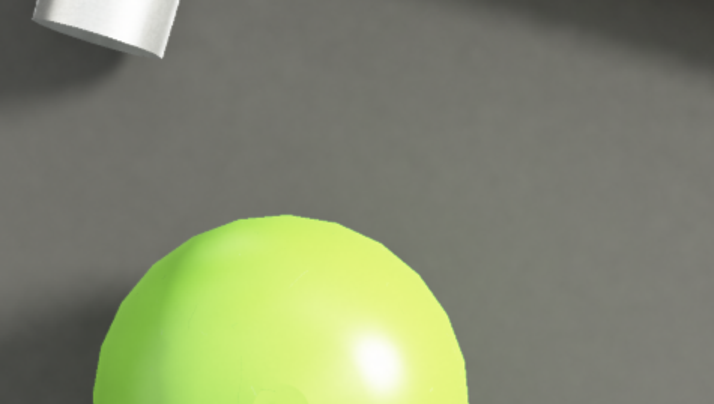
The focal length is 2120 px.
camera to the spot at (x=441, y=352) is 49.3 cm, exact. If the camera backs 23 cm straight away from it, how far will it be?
72.3 cm.
